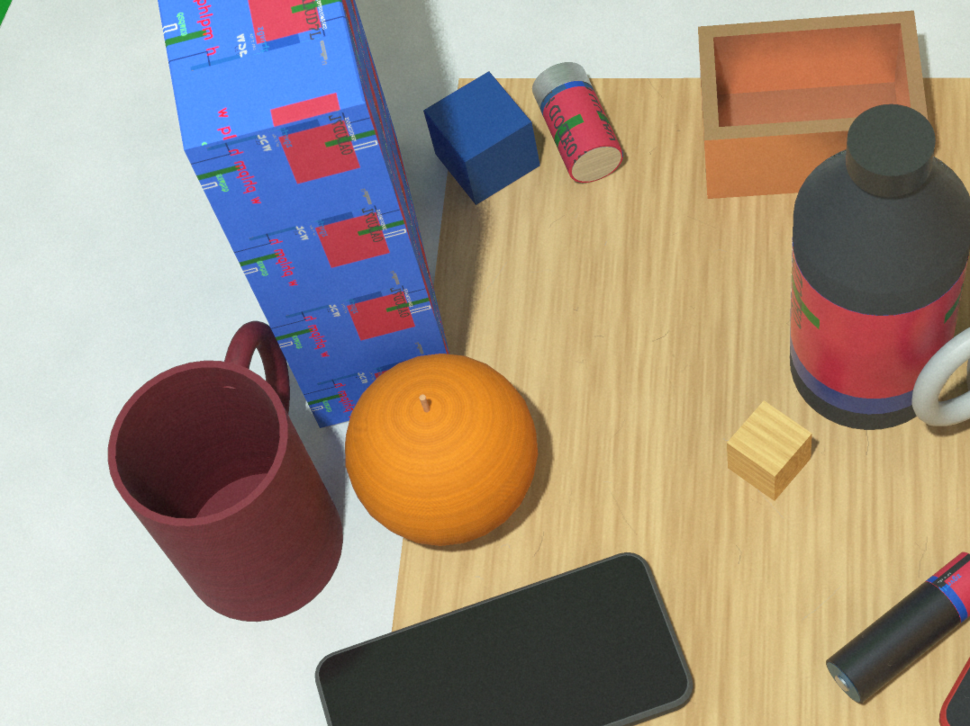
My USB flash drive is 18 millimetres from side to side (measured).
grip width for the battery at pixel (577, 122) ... 25 millimetres
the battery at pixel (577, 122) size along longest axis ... 56 millimetres
